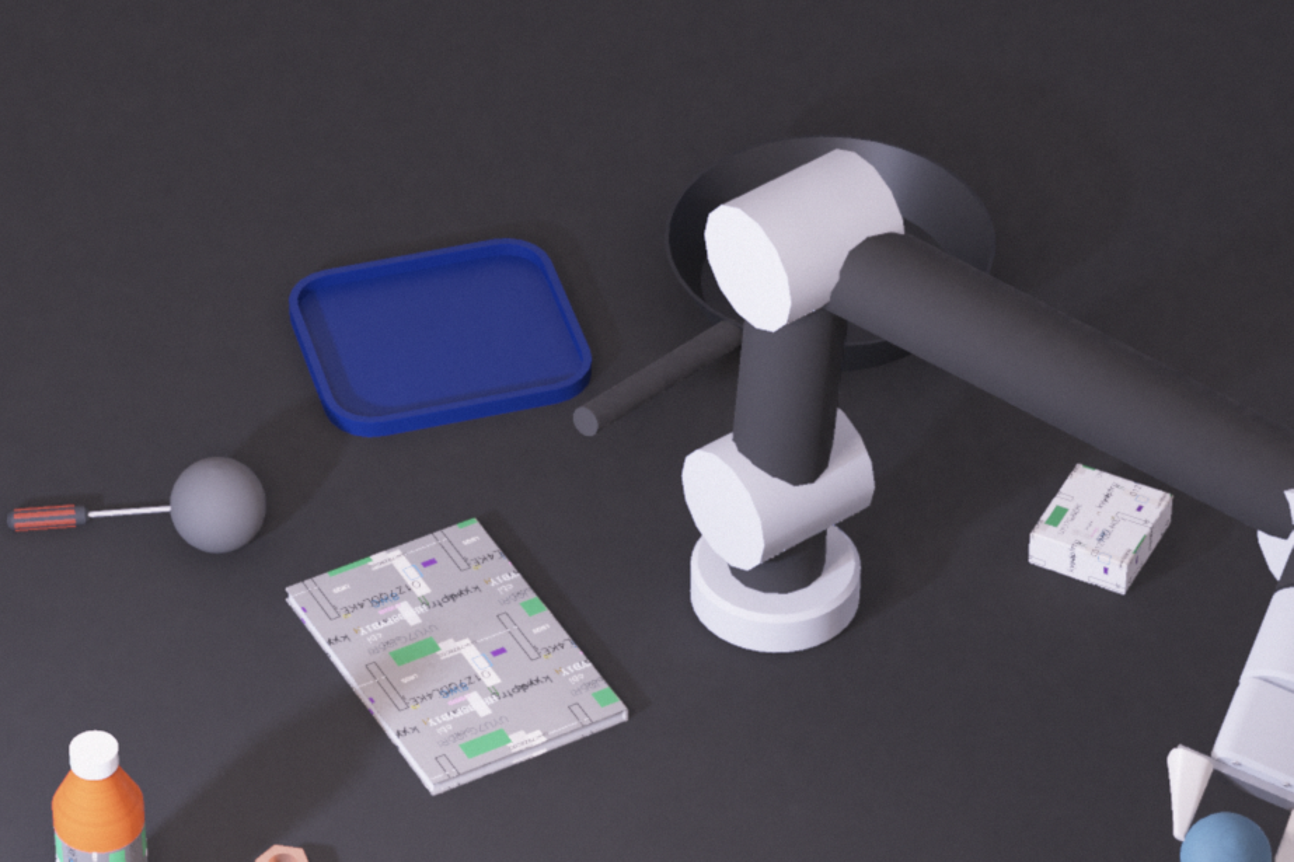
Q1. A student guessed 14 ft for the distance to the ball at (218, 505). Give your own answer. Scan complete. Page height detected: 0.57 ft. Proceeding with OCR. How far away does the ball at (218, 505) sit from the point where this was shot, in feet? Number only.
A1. 13

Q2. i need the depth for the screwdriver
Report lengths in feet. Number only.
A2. 13

